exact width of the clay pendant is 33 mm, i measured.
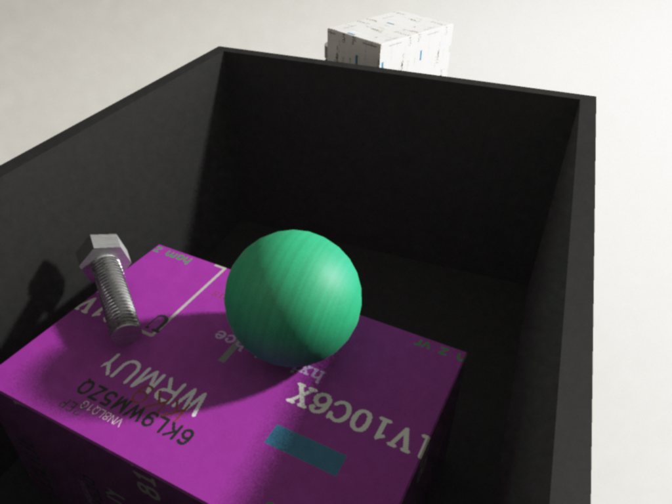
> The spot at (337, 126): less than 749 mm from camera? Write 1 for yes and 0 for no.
1
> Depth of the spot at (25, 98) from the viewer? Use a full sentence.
Along the camera's viewing axis, the spot at (25, 98) is 824 mm out.
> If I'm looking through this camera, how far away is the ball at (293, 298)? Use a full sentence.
Relative to the camera, the ball at (293, 298) sits at a depth of 244 mm.
